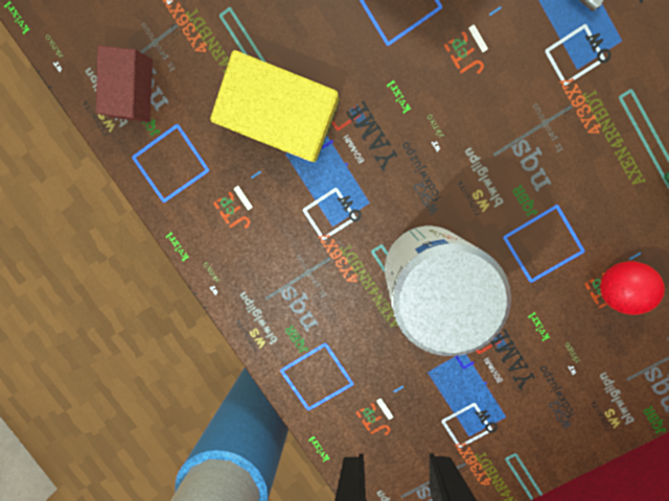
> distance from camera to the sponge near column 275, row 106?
around 331 millimetres
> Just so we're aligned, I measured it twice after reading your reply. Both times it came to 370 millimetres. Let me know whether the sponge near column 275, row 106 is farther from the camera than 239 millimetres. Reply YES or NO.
YES
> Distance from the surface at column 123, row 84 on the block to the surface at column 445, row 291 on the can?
around 326 millimetres
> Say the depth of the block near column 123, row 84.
around 377 millimetres
